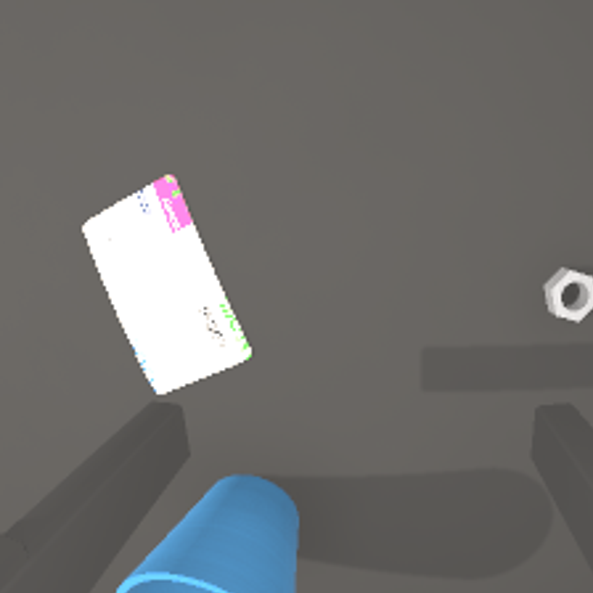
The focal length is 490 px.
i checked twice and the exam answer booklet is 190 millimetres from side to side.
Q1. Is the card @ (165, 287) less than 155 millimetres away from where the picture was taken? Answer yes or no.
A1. no

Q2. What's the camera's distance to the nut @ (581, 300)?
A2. 178 millimetres

